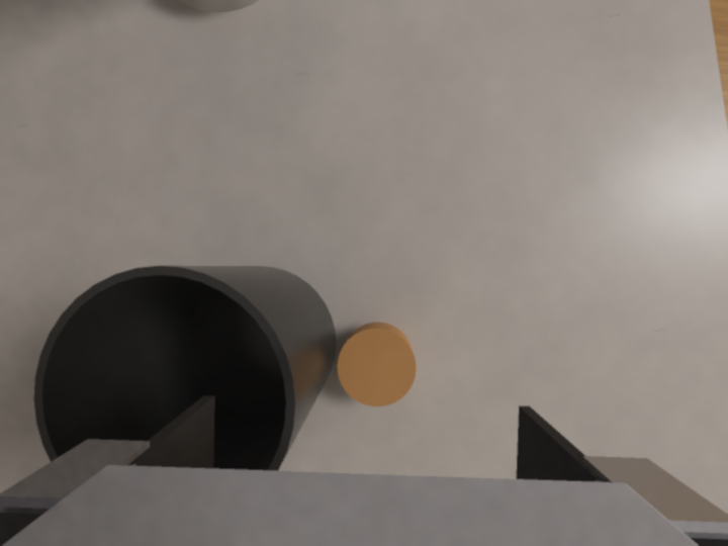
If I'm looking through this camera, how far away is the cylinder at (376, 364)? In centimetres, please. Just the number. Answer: 19.3
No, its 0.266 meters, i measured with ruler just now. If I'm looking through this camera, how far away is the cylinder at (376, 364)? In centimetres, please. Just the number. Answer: 26.6
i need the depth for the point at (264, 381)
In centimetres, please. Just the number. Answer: 29.7
